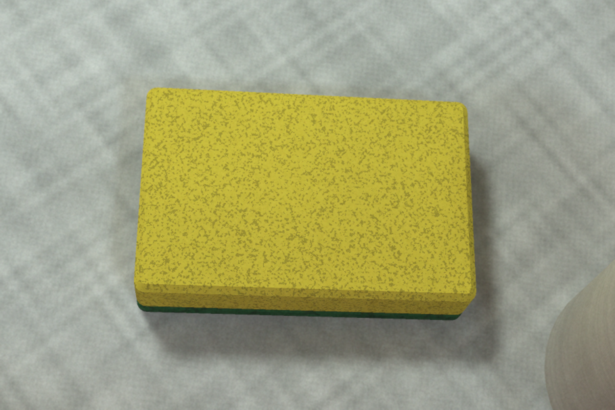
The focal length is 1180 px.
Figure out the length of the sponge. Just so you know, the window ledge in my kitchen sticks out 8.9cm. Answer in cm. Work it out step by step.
Depth ≈ 36.5 cm
Edge pixels: (139, 199), (471, 208)
Apparent span = sqrt((471 - 139)^2 + (208 - 199)^2) = 332 px
True span = depth * apparent span / focal length = 36.5 * 332 / 1180 = 10.3 cm
